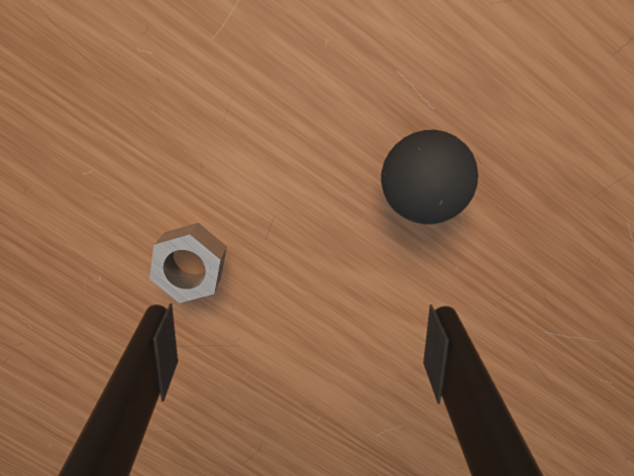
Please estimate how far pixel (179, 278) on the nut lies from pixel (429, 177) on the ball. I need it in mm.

I'd say 131 mm.

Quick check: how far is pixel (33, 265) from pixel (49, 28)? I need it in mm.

approx 119 mm

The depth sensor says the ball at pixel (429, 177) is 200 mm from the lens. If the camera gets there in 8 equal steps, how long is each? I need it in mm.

That comes to 25 mm.

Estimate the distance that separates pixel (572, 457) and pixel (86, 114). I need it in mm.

Straight line: 311 mm.

